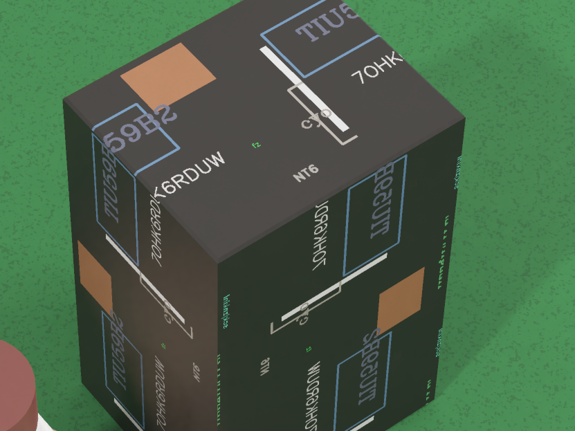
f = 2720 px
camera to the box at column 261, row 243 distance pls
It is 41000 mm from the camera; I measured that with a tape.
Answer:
That 41000 mm doesn't fit this picture. I'd estimate 654 mm.
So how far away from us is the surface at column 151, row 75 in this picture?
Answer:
683 mm.
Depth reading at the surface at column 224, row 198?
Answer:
659 mm.
